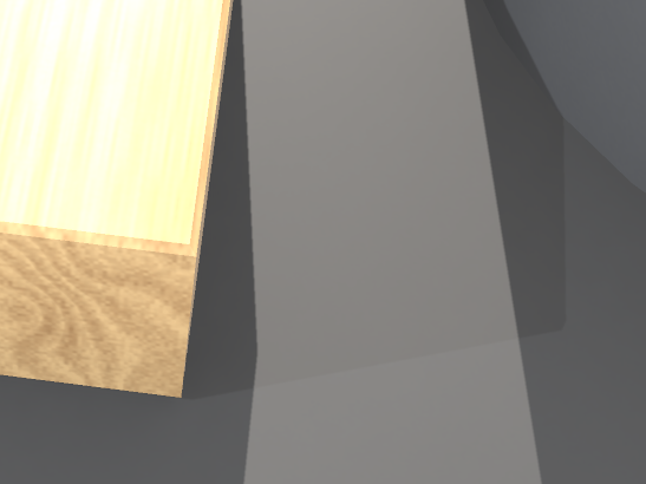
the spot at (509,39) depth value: 270 mm
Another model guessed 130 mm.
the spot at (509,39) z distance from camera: 270 mm
